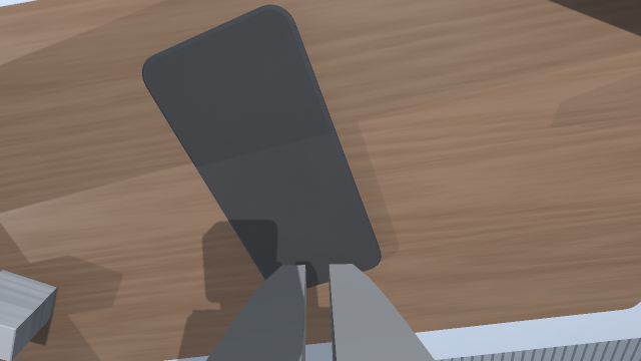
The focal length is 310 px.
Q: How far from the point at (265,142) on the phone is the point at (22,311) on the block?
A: 18 cm
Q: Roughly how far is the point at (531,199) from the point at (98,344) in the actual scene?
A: 31 cm
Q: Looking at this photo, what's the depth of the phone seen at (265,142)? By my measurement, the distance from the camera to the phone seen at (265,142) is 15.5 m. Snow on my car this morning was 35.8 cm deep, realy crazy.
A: 15.5 m can't be right. It looks like about 15.5 cm.
